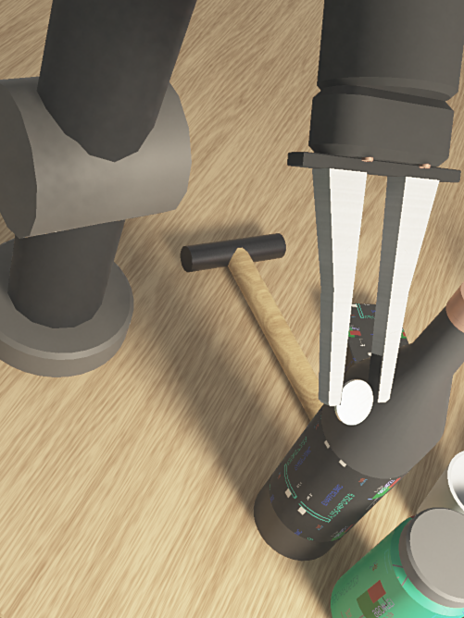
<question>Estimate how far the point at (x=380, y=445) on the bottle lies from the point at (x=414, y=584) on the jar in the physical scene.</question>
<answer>10.2cm</answer>
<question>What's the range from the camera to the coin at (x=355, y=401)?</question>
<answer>39.8cm</answer>
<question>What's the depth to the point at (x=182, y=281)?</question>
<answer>82.2cm</answer>
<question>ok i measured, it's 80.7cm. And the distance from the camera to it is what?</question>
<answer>80.7cm</answer>
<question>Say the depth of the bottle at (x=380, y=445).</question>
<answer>52.2cm</answer>
